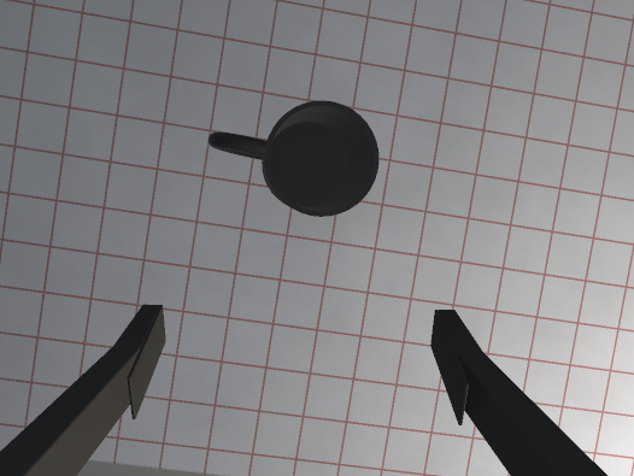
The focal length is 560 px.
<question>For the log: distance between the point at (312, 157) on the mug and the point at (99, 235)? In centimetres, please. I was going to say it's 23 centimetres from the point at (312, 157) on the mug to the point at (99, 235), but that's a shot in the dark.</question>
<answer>Approximately 17 centimetres.</answer>
